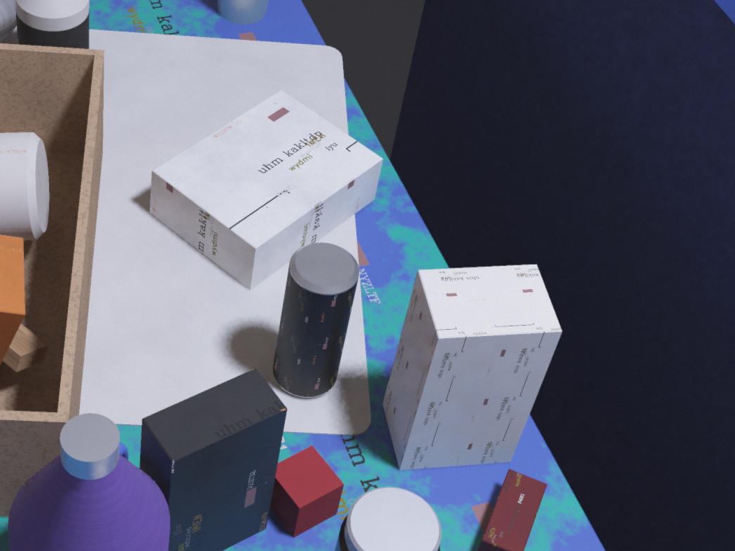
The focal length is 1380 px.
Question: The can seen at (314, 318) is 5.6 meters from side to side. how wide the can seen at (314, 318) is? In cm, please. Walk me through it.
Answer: 5.6 meters can't be right, so I'll go by the picture.
Distance from the camera ≈ 105.5 cm
Edges: (281, 314), (347, 325)
Span in the image = √((347 − 281)² + (325 − 314)²) = 67 px
True span = distance from the camera × span in the image / focal length = 105.5 × 67 / 1380 = 5.1 cm
